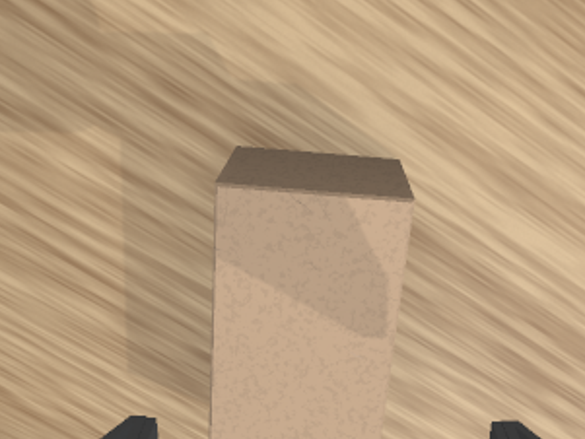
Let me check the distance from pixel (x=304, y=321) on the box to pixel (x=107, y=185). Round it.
0.08 m
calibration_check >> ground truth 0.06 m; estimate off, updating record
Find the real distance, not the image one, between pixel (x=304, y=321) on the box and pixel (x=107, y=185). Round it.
0.06 m
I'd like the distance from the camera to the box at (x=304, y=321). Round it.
0.12 m
